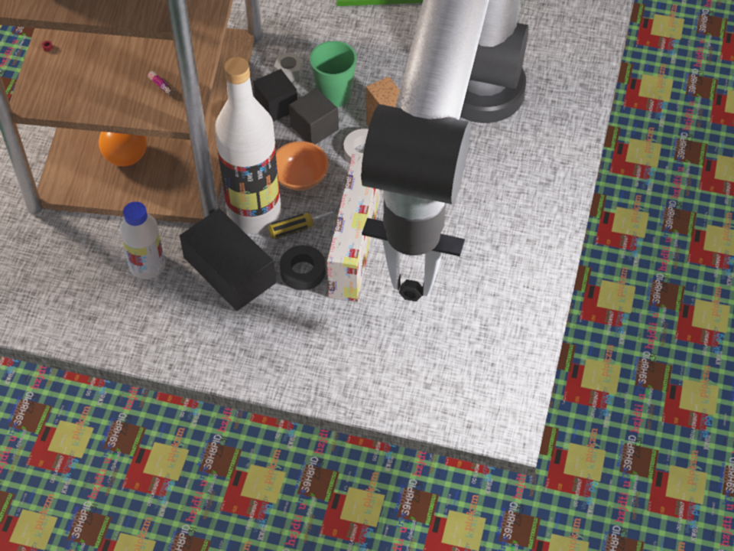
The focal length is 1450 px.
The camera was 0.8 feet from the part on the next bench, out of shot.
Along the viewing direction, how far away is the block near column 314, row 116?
6.8 feet.
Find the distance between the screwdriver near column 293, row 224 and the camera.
6.5 feet.
